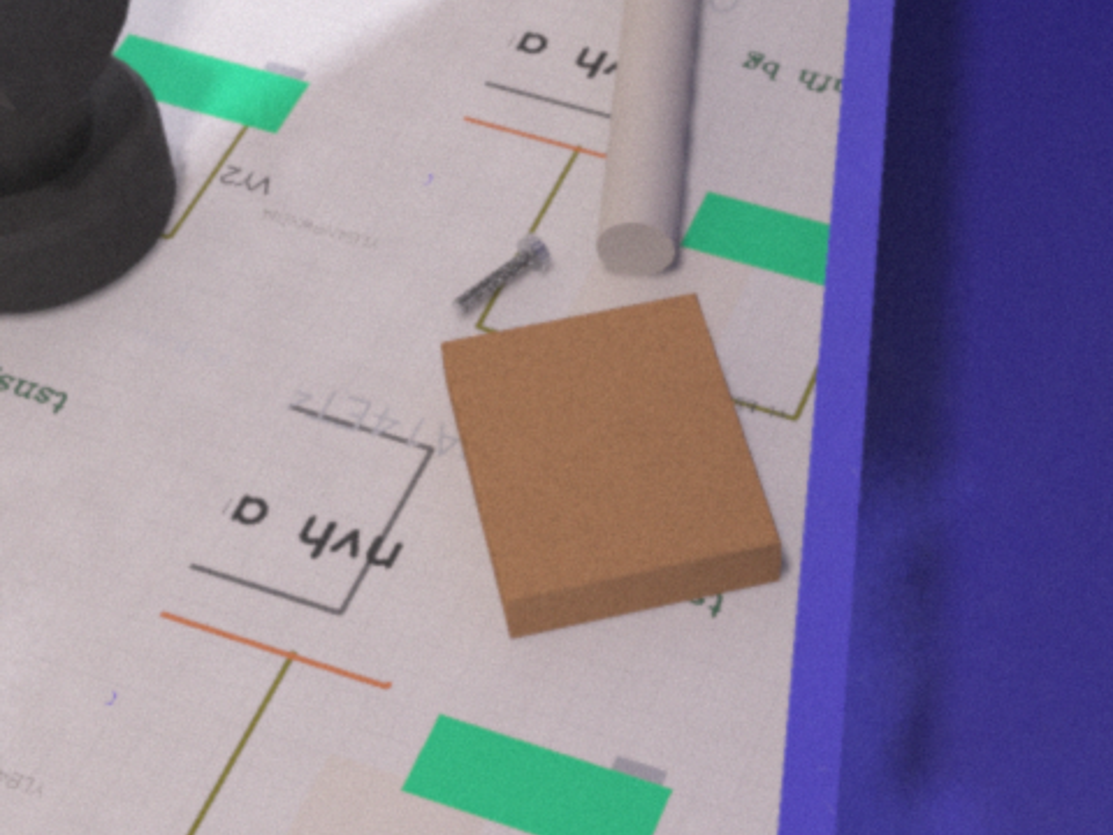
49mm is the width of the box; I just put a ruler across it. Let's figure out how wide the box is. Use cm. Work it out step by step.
Real size: about 4.9 cm (from the question)
There's nothing to calculate: the width is 4.9 cm.
